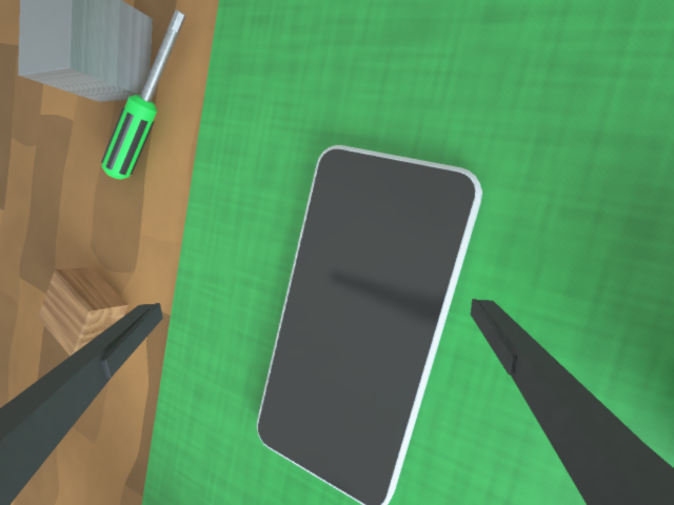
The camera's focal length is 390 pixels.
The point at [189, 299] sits 22.9 centimeters from the camera.
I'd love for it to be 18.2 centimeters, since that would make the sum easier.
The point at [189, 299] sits 22.9 centimeters from the camera.
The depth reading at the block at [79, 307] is 23.4 centimeters.
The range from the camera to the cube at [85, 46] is 20.3 centimeters.
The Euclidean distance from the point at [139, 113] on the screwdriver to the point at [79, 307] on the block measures 12.2 centimeters.
